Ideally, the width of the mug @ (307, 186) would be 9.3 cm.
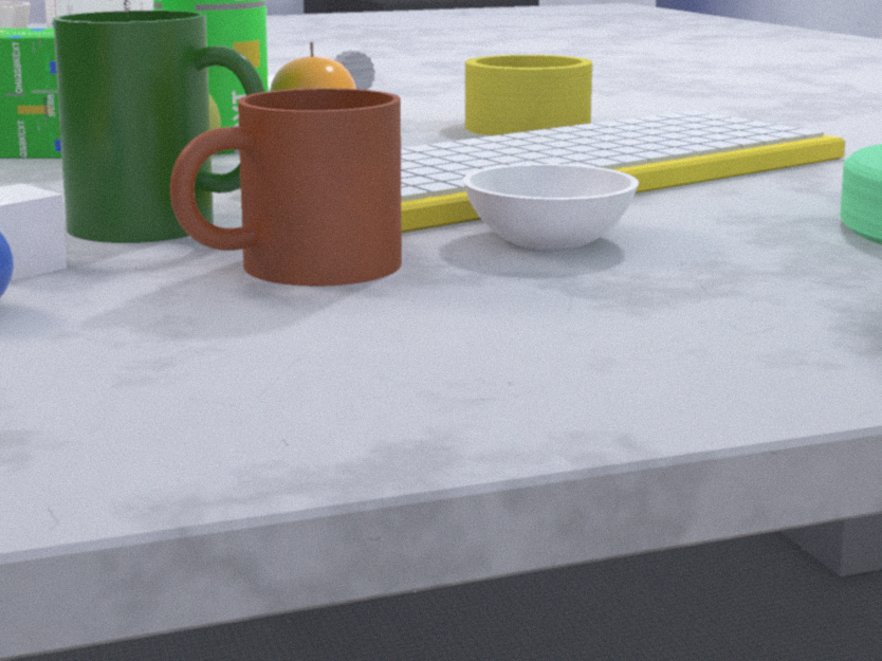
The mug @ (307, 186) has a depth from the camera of 56.6 cm.
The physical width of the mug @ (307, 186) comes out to 10 cm.
